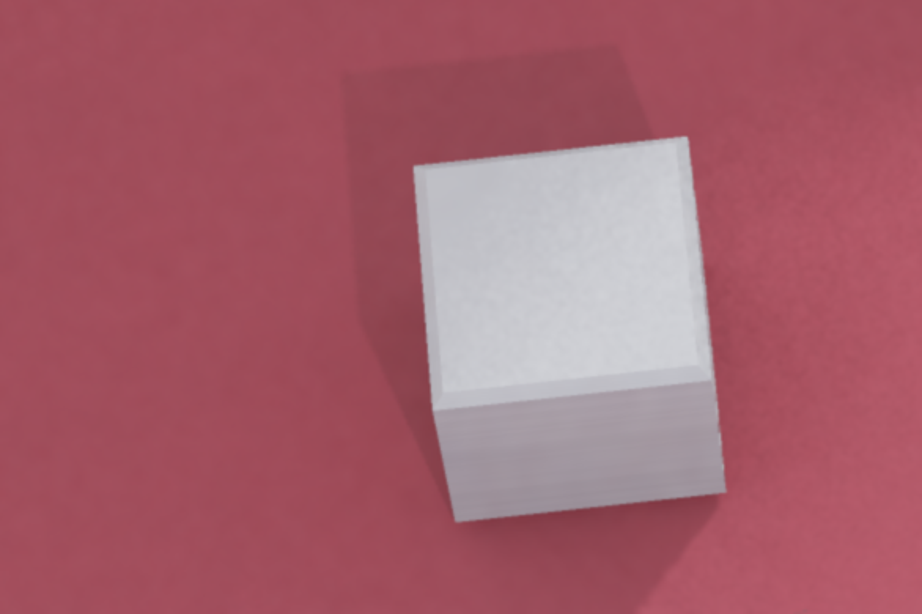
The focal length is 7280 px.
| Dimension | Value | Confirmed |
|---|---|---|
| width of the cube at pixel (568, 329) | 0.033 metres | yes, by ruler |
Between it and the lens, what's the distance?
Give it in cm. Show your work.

Real span ≈ 3.3 cm (given)
Opposite edges: (429, 344), (707, 314)
Span in pixels = √((707 − 429)² + (344 − 314)²) = 280 px
Depth = focal length × real span / span in pixels = 7280 × 3.3 / 280 = 85.8 cm
